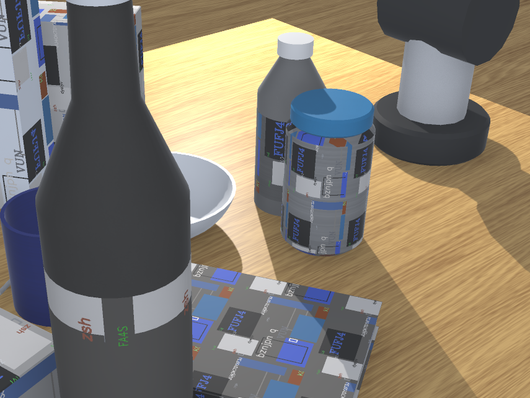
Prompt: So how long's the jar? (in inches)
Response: About 5.3 inches

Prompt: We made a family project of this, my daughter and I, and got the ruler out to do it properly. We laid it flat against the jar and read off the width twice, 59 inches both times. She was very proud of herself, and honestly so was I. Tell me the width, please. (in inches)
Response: Roughly 2.7 inches. The 59 inches figure must have the wrong number or unit.

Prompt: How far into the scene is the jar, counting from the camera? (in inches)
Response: About 25.8 inches

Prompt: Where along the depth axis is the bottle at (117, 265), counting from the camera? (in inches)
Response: About 15.6 inches

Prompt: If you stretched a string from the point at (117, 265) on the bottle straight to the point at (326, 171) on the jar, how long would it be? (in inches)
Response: About 11.8 inches

